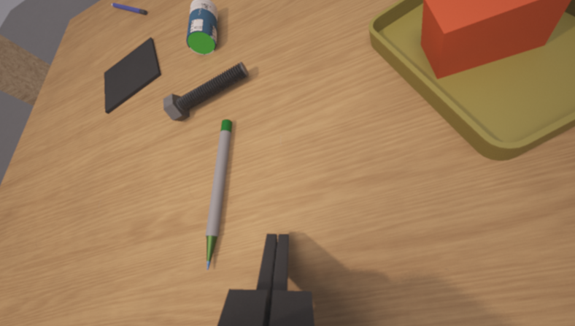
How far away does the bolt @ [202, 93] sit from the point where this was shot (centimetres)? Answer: 26.2 centimetres
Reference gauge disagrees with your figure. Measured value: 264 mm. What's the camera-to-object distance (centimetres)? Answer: 26.4 centimetres
